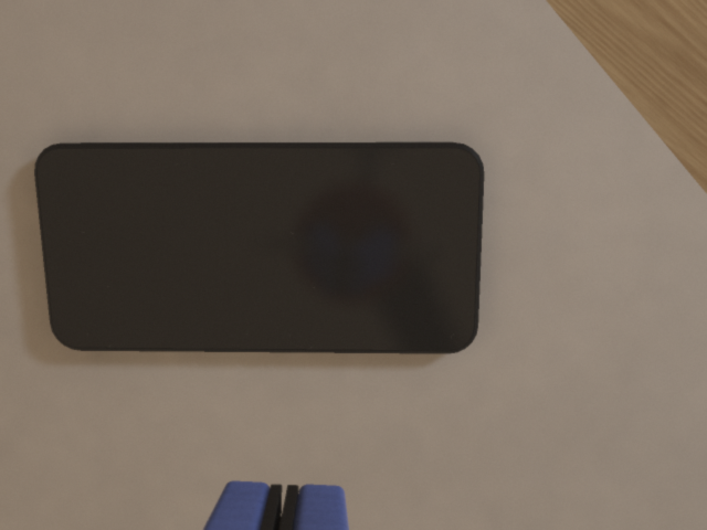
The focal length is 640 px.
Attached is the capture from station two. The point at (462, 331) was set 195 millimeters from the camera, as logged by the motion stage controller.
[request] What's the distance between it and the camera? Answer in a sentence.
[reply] That's given as 195 millimeters.
